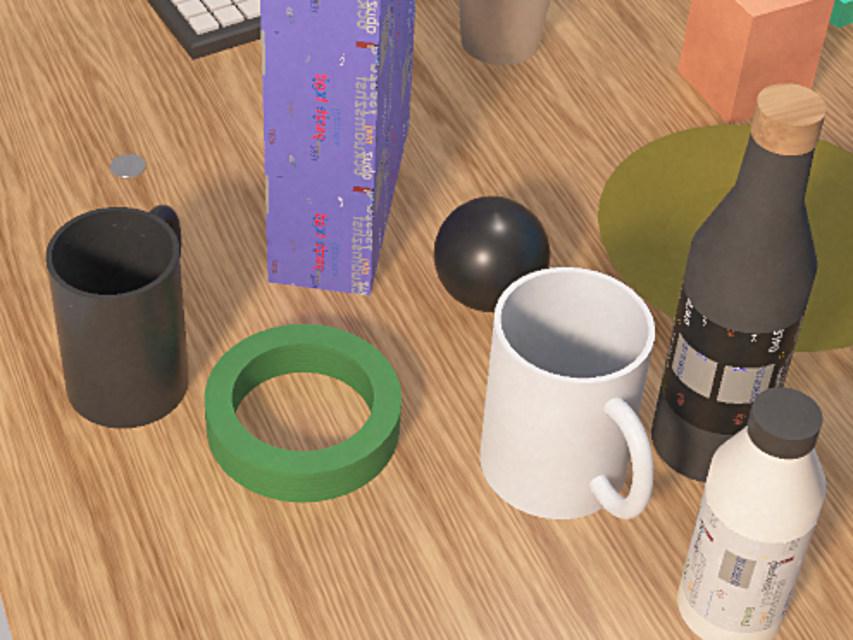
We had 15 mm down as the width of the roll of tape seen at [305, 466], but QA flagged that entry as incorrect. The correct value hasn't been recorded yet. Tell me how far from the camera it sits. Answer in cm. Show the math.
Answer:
Real size: about 10.3 cm
Edge pixels: (205, 413), (400, 413)
Size in the image = 400 - 205 = 195 px
Focal length: about 1650 px
Depth = focal length * real size / size in the image = 1650 * 10.3 / 195 = 87.2 cm
